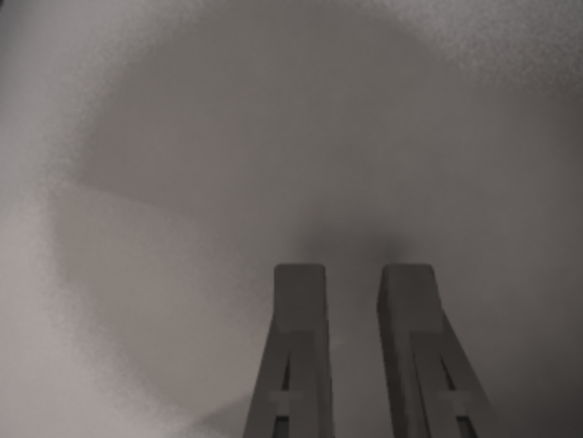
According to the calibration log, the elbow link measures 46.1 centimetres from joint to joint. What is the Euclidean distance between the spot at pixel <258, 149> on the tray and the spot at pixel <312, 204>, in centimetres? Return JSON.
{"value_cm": 1.3}
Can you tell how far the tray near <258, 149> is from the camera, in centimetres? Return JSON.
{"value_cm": 10.1}
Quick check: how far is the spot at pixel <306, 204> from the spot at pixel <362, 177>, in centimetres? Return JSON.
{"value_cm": 1.1}
